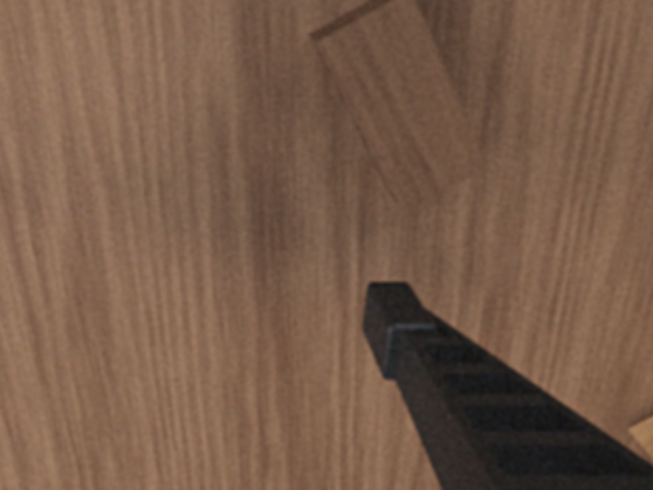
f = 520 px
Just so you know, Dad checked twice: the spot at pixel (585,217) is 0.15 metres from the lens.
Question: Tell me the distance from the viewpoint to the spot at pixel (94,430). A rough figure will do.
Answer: 0.16 metres.

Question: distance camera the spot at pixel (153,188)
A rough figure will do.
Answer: 0.13 metres.

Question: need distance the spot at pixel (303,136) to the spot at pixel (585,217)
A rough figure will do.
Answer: 0.07 metres.

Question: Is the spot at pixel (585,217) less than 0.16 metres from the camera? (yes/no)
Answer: Yes.

